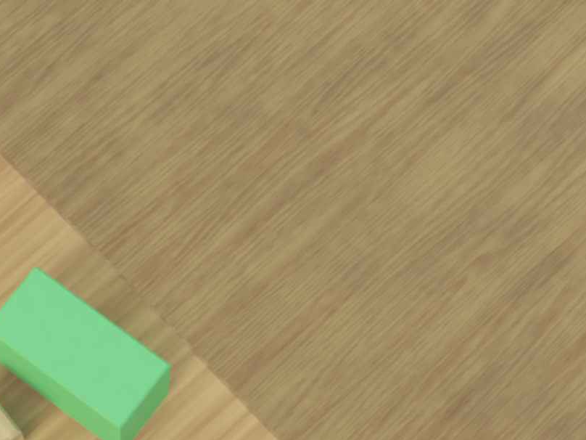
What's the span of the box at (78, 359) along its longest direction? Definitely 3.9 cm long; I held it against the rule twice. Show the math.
True size: about 3.9 cm (as stated)
So the length is 3.9 cm.
